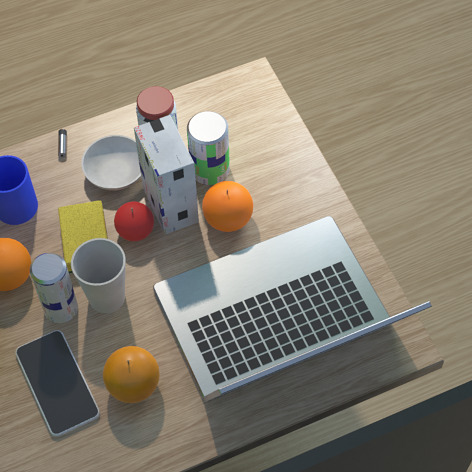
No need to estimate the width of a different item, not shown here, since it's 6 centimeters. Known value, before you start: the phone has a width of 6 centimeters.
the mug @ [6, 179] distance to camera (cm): 140
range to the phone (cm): 128
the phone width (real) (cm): 6
